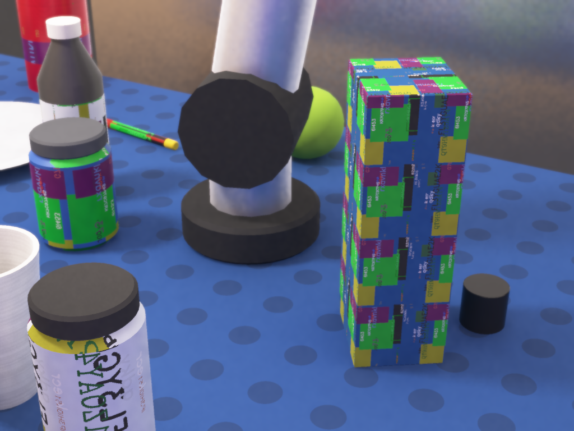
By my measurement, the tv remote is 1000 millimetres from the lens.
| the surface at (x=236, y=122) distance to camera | 671 millimetres |
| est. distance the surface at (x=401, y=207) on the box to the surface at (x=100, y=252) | 313 millimetres |
